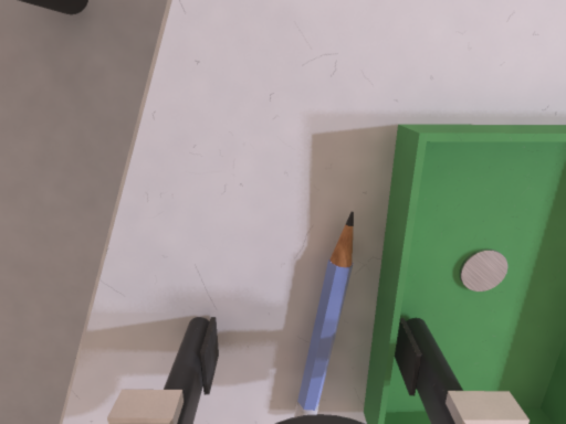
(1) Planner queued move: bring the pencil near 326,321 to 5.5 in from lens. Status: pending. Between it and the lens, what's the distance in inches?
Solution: In camera coordinates, the pencil near 326,321 has a depth of 6.3 in.
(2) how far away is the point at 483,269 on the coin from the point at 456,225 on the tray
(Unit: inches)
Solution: Measured point to point, the point at 456,225 on the tray and the point at 483,269 on the coin are 1 in apart.
